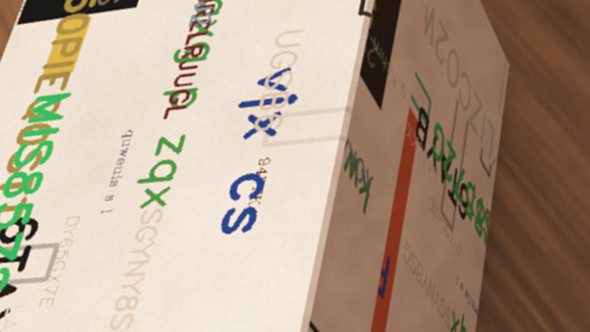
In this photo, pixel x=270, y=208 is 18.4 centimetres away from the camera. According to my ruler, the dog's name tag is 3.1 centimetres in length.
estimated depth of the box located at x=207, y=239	18.5 centimetres.
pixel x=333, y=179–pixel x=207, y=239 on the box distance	1.8 centimetres.
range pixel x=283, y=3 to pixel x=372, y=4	1.4 centimetres.
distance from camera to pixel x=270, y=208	18.4 centimetres.
